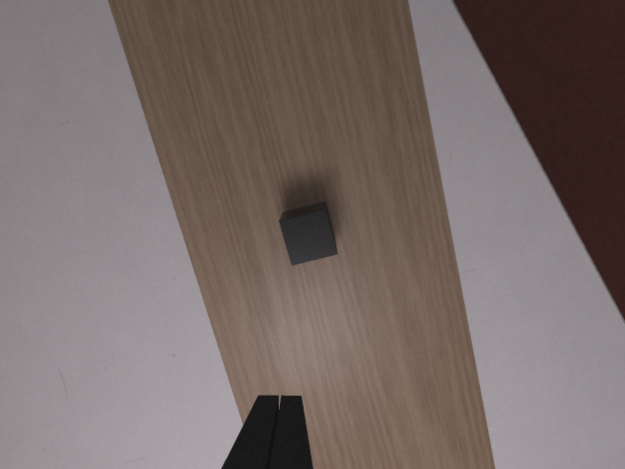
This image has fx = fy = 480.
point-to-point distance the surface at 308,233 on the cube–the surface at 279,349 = 12.4 centimetres
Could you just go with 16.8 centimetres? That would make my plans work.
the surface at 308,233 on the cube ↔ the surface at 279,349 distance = 12.4 centimetres
